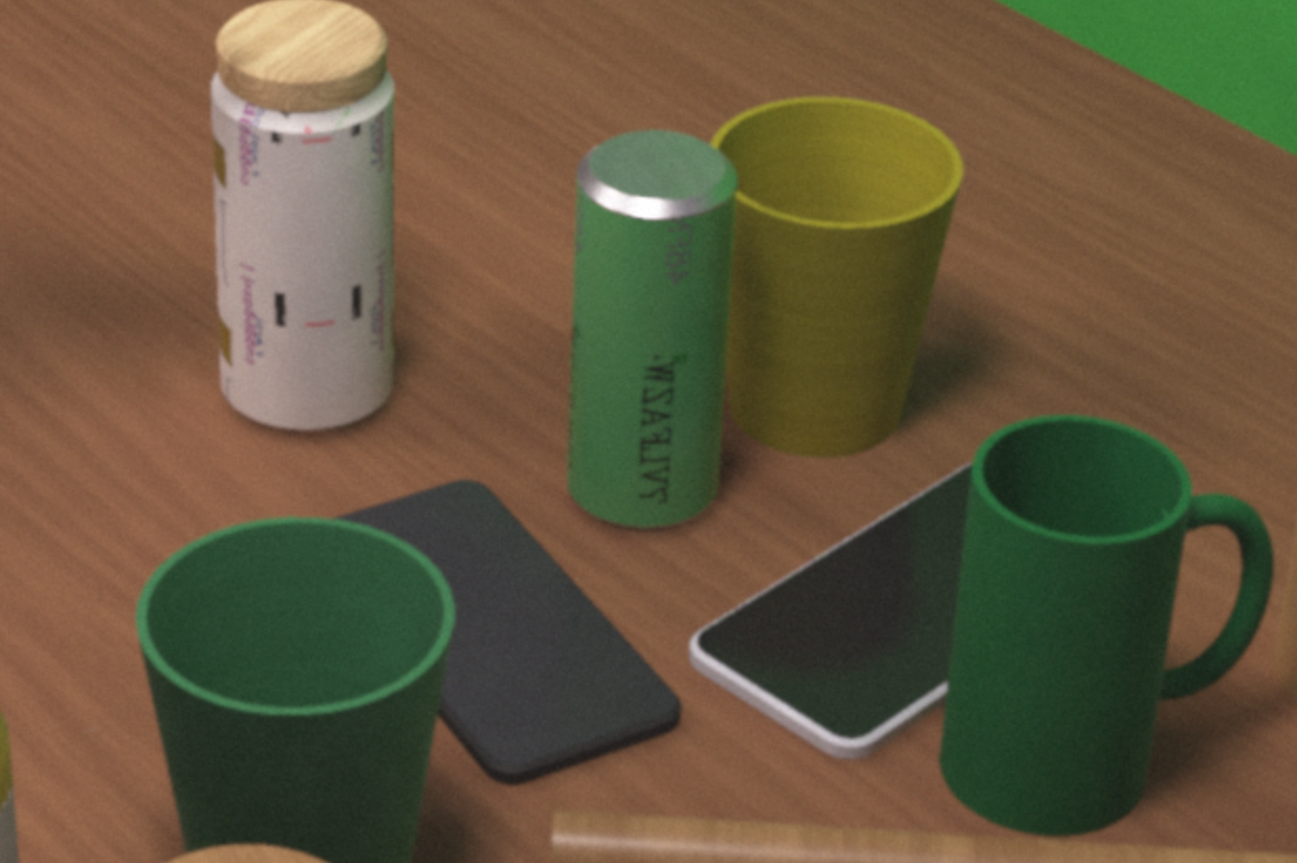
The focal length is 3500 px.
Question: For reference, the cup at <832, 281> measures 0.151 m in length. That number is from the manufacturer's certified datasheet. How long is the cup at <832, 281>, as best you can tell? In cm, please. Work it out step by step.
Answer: Physical span: about 15.1 cm (as stated)
Answer: 15.1 cm
